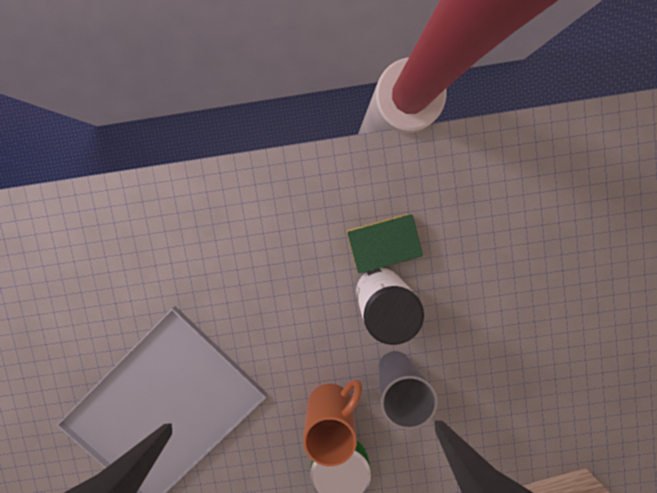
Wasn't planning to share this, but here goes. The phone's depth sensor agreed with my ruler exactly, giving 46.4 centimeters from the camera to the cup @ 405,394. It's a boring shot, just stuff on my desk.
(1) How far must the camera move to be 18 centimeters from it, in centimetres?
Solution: 28.4 centimeters
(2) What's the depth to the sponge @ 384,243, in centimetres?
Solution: approximately 45.3 centimeters
